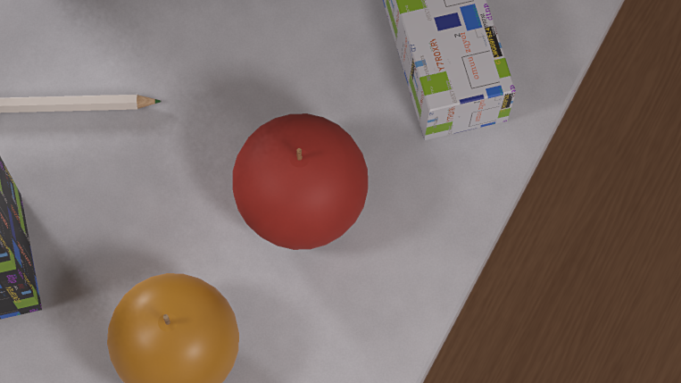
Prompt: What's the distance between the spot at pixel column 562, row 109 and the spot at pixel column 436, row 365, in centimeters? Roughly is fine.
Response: 86 centimetres

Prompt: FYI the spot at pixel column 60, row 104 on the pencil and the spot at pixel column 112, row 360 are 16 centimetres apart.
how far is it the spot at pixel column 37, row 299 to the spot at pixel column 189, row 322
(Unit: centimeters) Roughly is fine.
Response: 10 centimetres

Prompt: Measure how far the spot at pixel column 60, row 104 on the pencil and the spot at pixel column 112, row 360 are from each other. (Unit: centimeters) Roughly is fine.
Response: 16 centimetres

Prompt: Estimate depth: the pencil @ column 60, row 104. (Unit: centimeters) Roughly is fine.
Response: 81 centimetres

